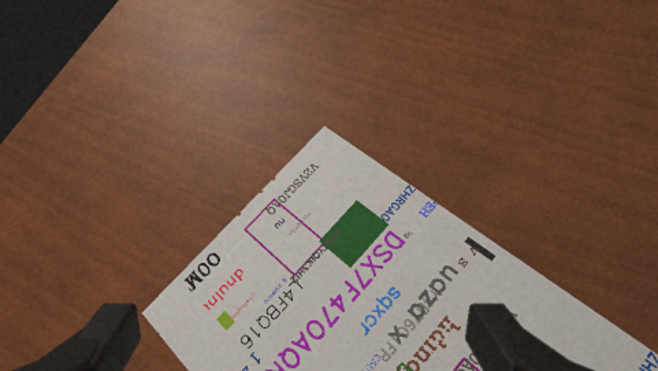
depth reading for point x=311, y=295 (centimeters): 31.2
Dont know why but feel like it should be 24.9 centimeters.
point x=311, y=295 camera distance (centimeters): 31.2
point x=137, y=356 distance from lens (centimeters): 31
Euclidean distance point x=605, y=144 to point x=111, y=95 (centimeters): 43.4
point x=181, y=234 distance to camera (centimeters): 34.9
